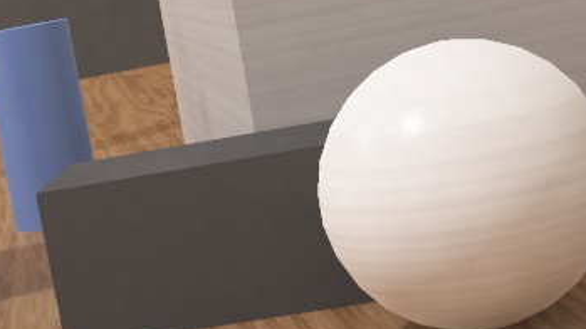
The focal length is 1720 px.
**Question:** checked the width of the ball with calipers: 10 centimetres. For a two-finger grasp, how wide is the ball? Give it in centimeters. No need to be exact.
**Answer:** It's 10 centimetres.

